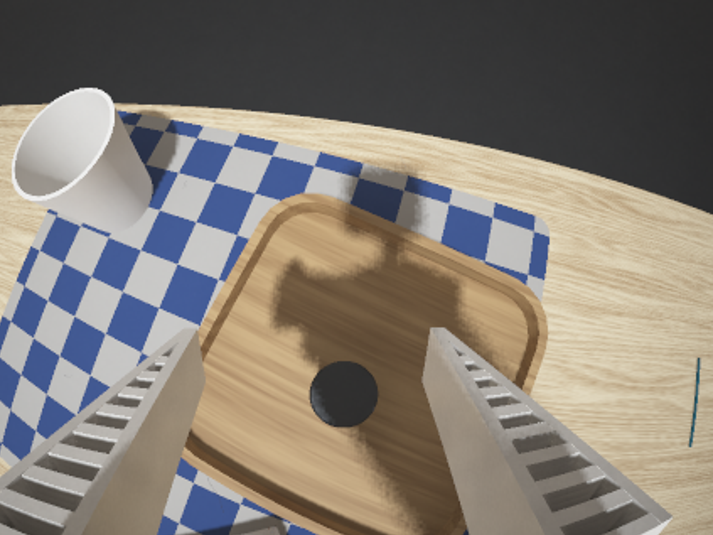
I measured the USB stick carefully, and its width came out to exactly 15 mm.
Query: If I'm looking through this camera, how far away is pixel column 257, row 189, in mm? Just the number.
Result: 262
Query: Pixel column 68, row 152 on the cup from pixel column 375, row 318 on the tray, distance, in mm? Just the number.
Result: 245
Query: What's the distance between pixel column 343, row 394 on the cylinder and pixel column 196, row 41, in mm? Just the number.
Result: 1348
